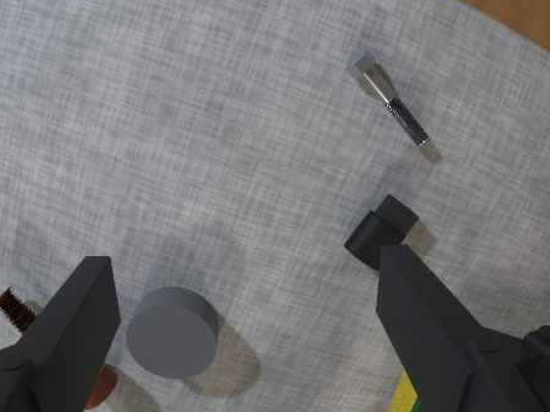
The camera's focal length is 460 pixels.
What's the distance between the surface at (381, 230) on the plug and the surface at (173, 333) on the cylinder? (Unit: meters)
Straight line: 0.116 metres.
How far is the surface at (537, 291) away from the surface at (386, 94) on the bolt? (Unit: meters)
Approximately 0.165 metres.
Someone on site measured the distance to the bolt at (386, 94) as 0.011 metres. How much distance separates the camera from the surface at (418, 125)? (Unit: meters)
Close to 0.21 metres.
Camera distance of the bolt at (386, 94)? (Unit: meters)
That 0.011 metres doesn't fit this picture. I'd estimate 0.203 metres.
